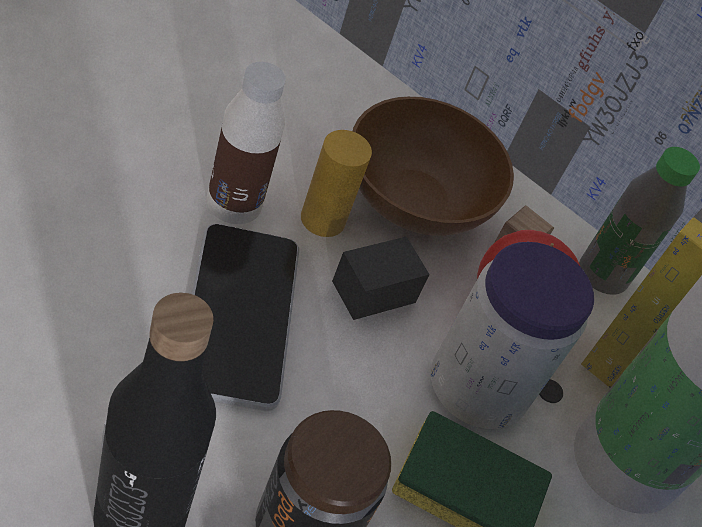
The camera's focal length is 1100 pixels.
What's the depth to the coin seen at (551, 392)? Around 86.2 centimetres.
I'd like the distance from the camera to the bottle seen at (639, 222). Maybe 87.5 centimetres.
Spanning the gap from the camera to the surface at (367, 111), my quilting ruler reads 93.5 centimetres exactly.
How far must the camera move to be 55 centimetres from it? Going by the figure you gave, it's 38.5 centimetres.
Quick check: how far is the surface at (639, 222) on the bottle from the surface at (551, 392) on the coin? It comes to 15.3 centimetres.
